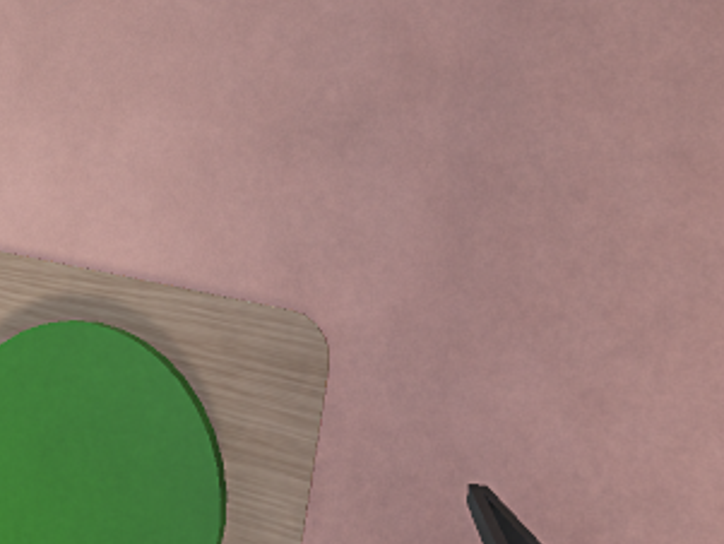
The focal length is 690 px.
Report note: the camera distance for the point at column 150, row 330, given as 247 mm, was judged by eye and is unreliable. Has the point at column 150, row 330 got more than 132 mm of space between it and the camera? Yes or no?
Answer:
yes
